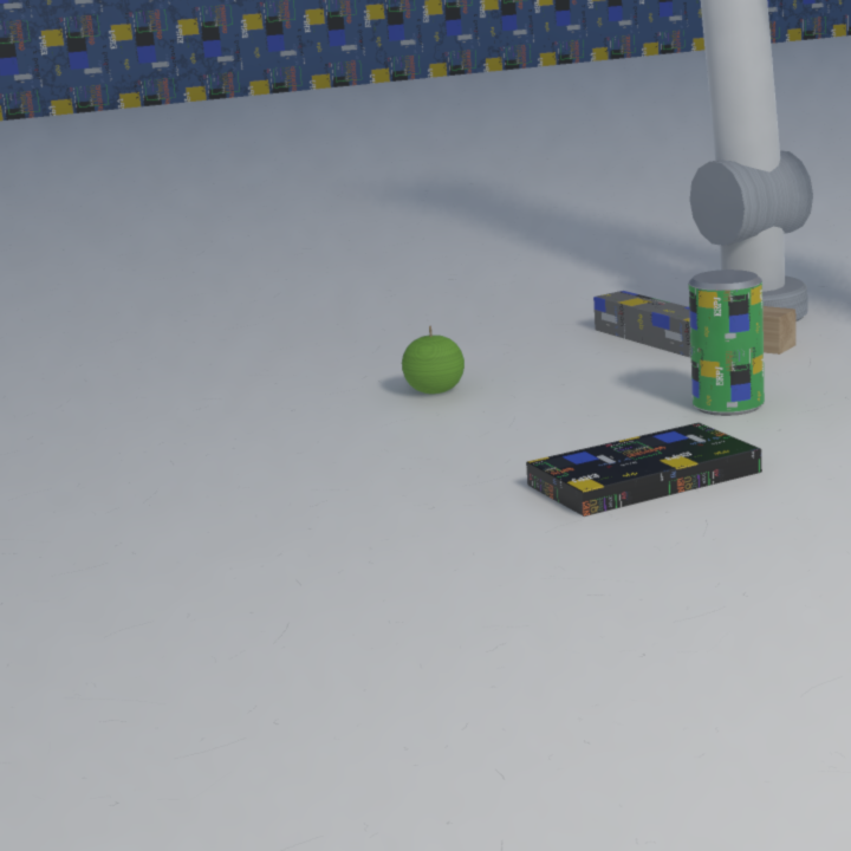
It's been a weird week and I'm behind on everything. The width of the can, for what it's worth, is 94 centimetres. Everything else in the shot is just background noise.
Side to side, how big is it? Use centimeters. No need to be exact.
It looks closer to 6 centimetres, so I'd double-check that 94 centimetres.
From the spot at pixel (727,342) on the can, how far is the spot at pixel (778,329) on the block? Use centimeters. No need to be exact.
22 centimetres
